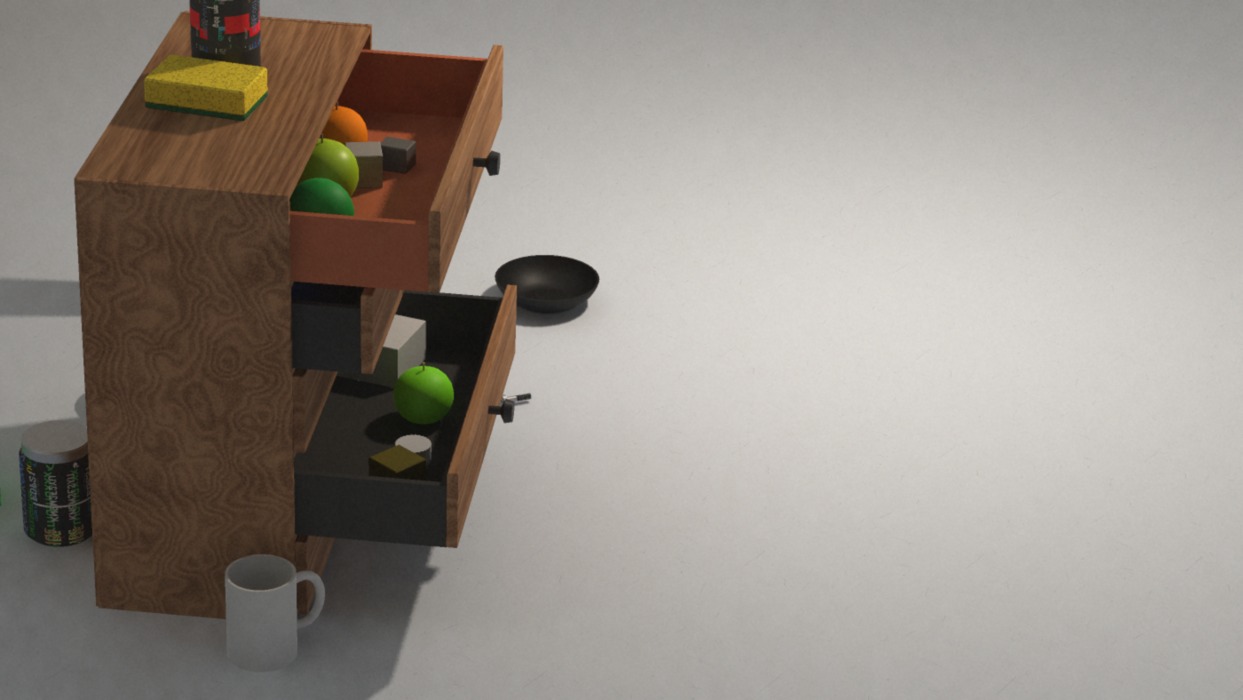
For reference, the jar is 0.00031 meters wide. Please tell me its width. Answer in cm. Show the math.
0.00031 meters can't be right, so I'll go by the picture.
Distance from the camera ≈ 344.8 cm
Edges: (20, 485), (88, 481)
Size in pixels = √((88 - 20)² + (485 - 481)²) = 68 px
Focal length ≈ 3060 px
True size = distance from the camera × size in pixels / focal length = 344.8 × 68 / 3060 = 7.7 cm
